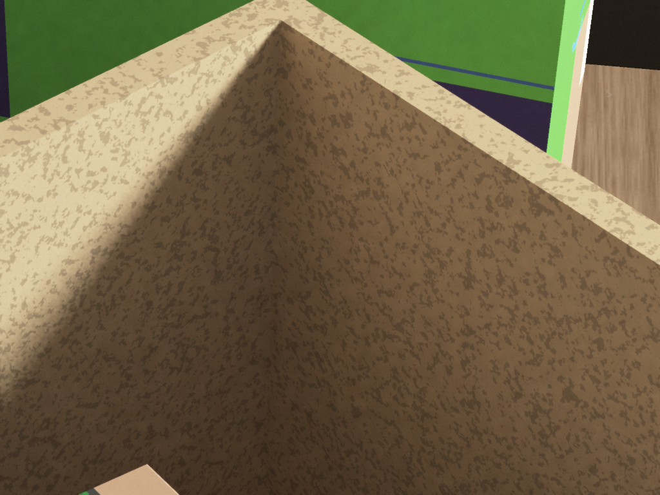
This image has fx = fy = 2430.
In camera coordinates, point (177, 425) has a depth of 569 millimetres.
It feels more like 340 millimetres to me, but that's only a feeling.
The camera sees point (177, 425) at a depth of 569 millimetres.
